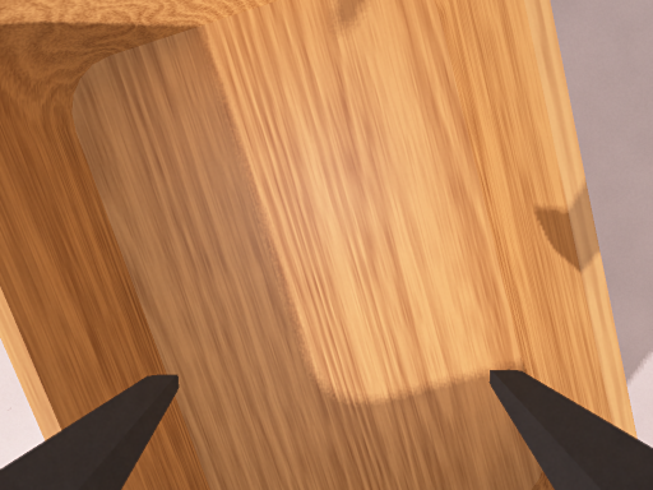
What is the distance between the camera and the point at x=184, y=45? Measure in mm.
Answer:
182 mm
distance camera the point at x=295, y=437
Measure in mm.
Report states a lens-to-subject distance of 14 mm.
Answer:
It looks closer to 210 mm, so I'd double-check that 14 mm.
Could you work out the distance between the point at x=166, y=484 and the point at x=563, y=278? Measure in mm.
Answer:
167 mm
